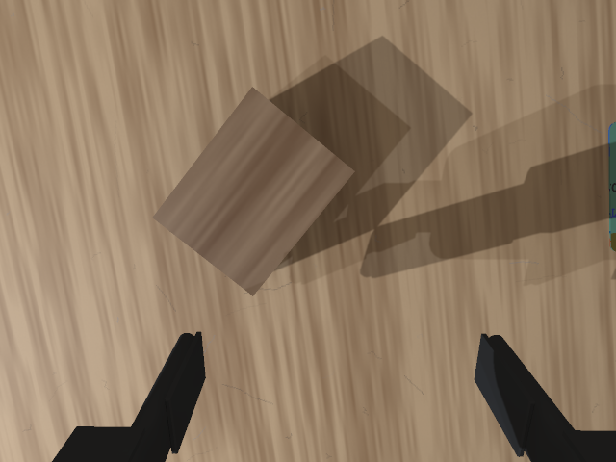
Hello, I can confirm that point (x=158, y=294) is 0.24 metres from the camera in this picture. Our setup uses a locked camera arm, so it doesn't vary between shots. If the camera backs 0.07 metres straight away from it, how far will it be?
0.31 metres
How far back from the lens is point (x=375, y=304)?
~0.24 metres
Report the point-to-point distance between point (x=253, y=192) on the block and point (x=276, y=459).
~0.171 metres
